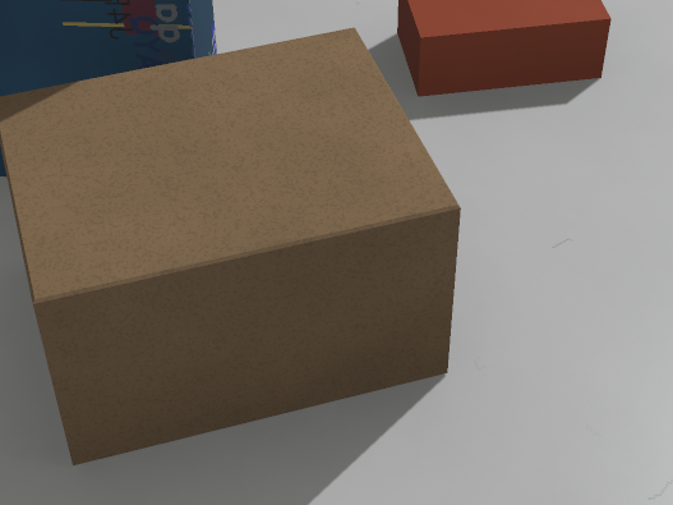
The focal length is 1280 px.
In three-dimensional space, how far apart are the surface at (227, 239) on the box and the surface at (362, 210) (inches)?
1.5
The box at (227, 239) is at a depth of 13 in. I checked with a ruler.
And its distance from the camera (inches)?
13
